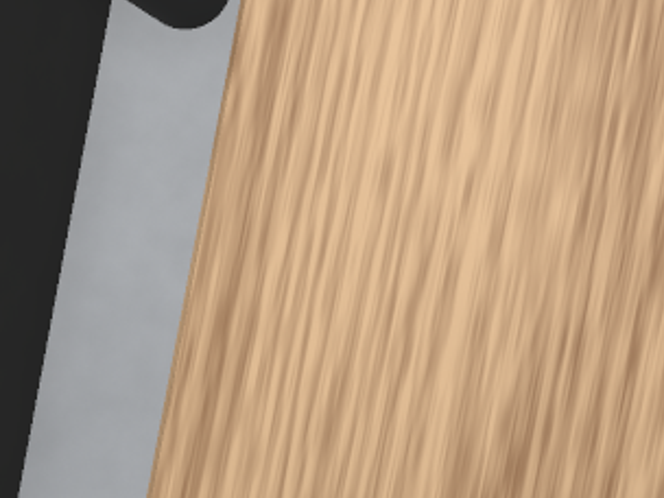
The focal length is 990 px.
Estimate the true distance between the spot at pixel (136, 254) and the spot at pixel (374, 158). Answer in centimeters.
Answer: 74.6
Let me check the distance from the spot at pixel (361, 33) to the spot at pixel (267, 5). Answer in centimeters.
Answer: 2.6
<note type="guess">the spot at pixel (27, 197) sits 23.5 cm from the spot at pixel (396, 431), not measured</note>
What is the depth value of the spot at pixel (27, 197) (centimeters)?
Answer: 89.9
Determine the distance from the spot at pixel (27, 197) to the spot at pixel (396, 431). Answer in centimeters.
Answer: 70
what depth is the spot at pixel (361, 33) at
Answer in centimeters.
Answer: 26.3
